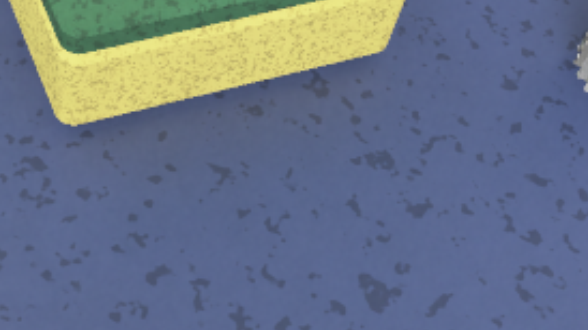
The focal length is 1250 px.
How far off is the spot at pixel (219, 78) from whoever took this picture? roughly 21.7cm
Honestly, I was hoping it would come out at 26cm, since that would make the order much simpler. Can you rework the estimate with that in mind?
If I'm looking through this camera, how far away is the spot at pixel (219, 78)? roughly 21.7cm
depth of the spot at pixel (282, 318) roughly 20cm
